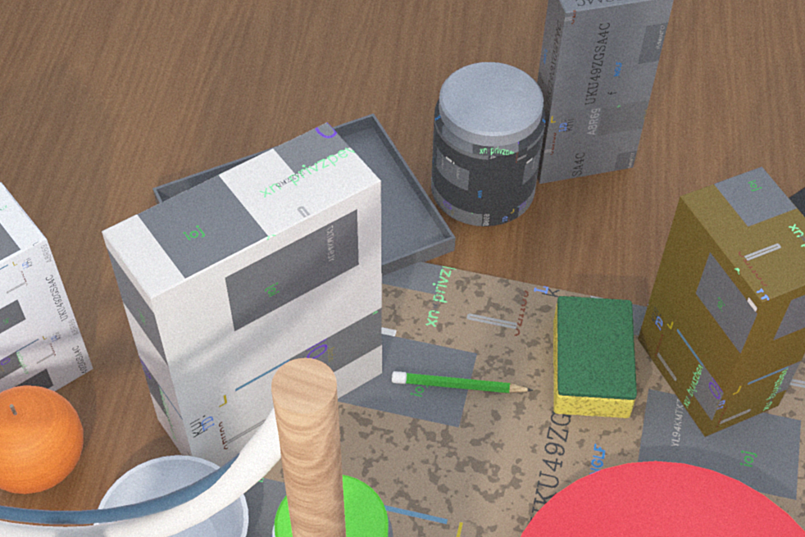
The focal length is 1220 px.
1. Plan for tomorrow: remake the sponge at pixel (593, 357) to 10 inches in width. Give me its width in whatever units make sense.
Roughly 2 inches
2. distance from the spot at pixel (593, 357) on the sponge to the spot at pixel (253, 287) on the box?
Roughly 11 inches
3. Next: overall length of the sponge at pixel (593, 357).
Roughly 4 inches
